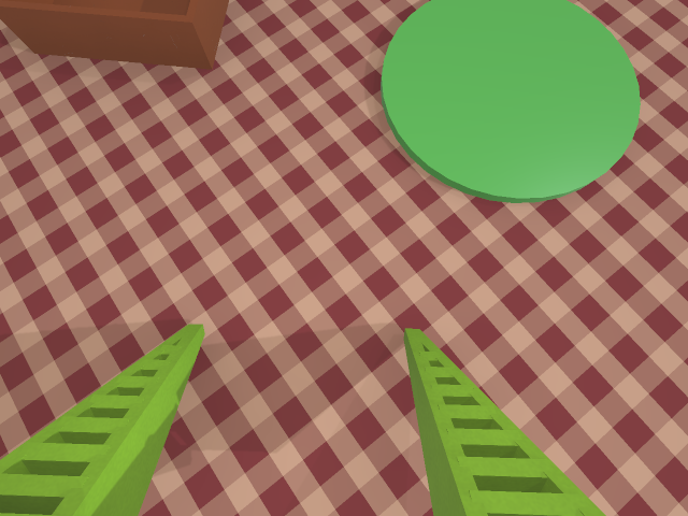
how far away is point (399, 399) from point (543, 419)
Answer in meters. 0.043
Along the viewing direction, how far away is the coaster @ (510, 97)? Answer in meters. 0.137
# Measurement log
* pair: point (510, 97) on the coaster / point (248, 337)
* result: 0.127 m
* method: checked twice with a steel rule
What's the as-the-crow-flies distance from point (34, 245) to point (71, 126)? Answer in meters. 0.048
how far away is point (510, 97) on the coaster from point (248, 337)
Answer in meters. 0.127
